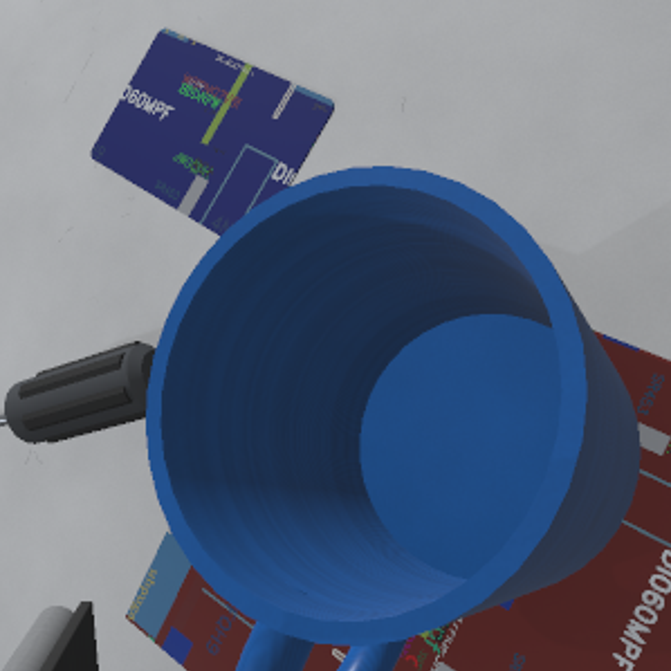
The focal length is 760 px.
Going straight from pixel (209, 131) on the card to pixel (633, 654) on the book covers 19.6 cm.
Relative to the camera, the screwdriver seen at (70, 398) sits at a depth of 22.8 cm.
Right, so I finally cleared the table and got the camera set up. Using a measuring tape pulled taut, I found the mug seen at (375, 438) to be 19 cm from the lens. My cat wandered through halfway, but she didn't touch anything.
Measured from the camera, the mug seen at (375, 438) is 19 cm away.
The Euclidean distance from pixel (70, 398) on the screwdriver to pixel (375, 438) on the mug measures 10 cm.
